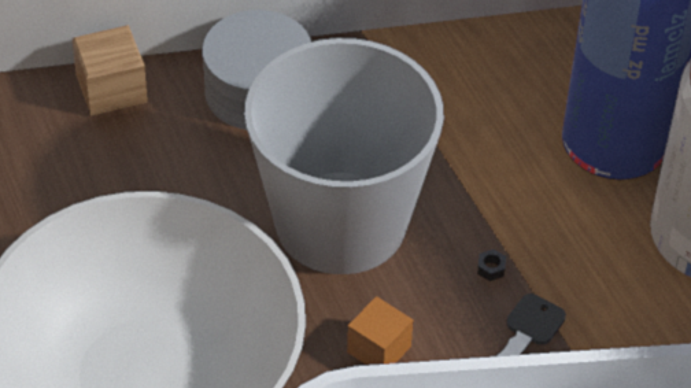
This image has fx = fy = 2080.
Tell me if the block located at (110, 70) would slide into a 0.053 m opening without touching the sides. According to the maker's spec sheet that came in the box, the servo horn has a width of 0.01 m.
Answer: yes
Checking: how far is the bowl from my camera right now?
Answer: About 0.965 m from the camera.
